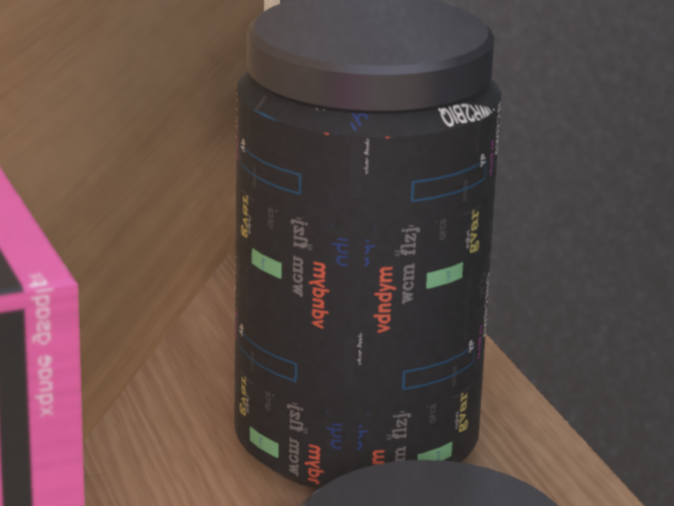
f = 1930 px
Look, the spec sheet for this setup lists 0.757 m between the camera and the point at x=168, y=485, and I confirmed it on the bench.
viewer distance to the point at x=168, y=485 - 0.757 m
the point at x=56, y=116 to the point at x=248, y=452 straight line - 0.164 m
